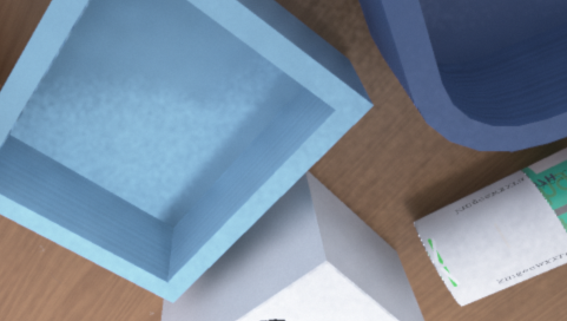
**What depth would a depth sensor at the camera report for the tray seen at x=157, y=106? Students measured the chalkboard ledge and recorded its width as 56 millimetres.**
Approximately 173 millimetres

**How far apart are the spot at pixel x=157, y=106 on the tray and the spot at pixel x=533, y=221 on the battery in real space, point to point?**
Approximately 124 millimetres

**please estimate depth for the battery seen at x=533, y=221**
Approximately 181 millimetres

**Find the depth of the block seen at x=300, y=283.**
Approximately 158 millimetres

